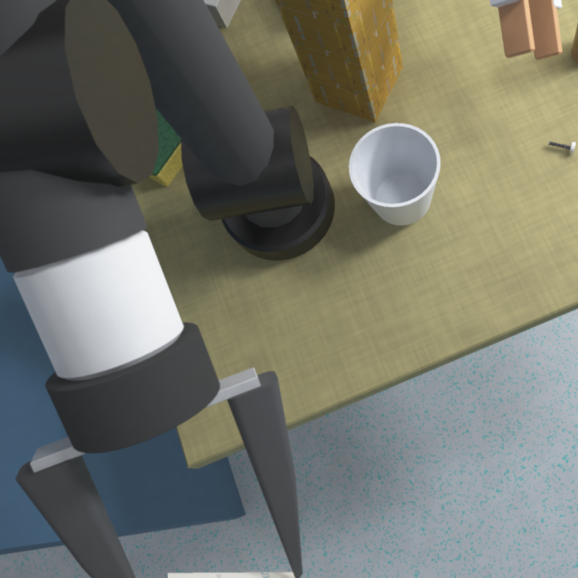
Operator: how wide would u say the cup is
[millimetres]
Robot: approximately 89 millimeters
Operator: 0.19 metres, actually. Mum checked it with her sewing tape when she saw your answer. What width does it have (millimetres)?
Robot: 190 millimeters
